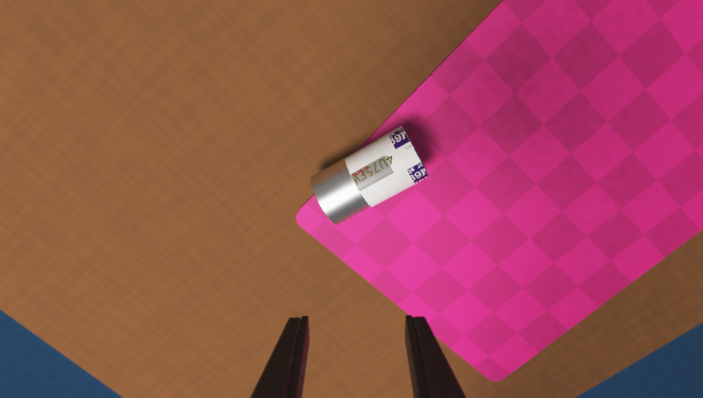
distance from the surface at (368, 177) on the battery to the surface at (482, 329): 15.7 cm
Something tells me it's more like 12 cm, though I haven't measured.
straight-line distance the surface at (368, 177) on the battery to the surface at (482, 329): 15.7 cm
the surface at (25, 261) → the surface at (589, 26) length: 37.9 cm
